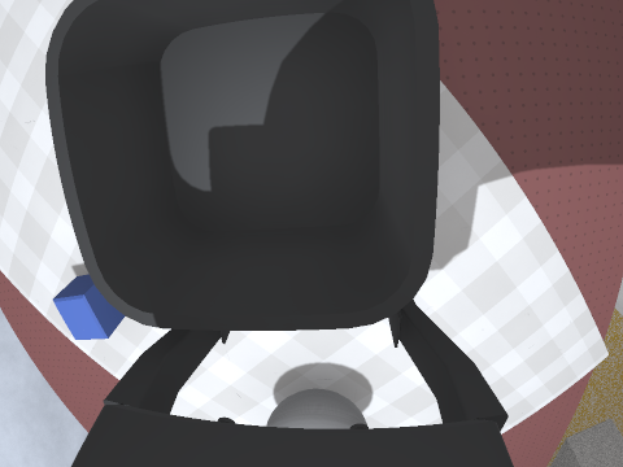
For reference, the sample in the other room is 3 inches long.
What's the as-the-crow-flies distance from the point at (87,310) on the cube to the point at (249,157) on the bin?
5 inches
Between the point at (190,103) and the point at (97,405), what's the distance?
11.3 inches
